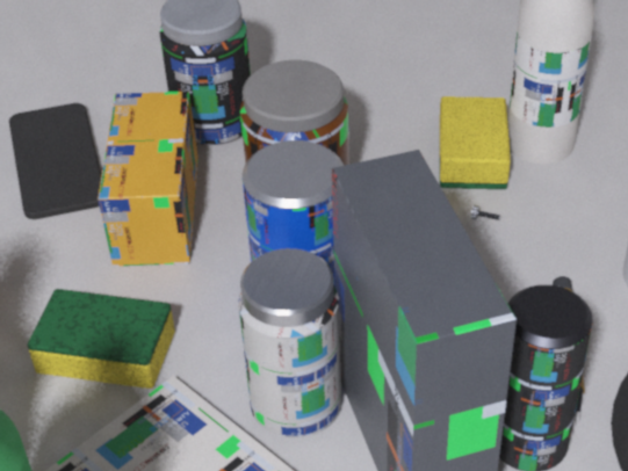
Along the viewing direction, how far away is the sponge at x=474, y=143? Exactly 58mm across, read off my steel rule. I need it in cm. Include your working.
Physical size ≈ 5.8 cm (your figure)
Edge pixels: (439, 143), (509, 143)
Size in the image = 509 − 439 = 70 px
Focal length ≈ 1200 px
Distance = focal length × physical size ÷ size in the image = 1200 × 5.8 ÷ 70 = 99.4 cm
